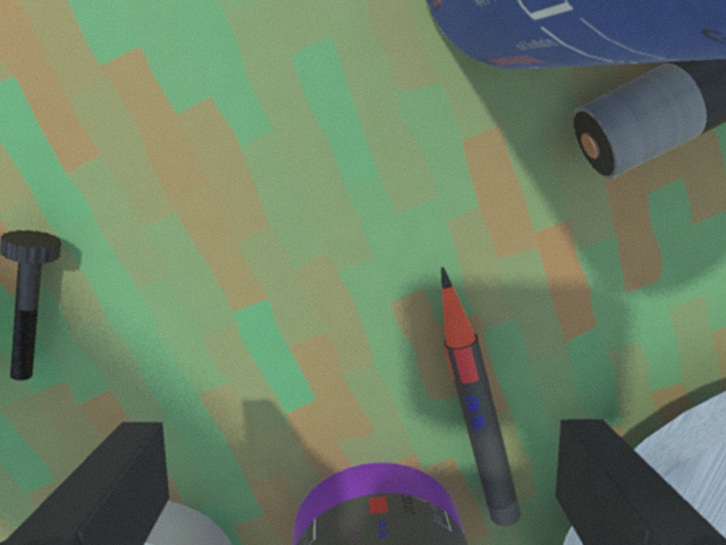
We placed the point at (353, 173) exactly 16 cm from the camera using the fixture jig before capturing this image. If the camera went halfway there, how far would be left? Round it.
8 cm.

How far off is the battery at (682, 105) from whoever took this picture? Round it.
Roughly 14 cm.

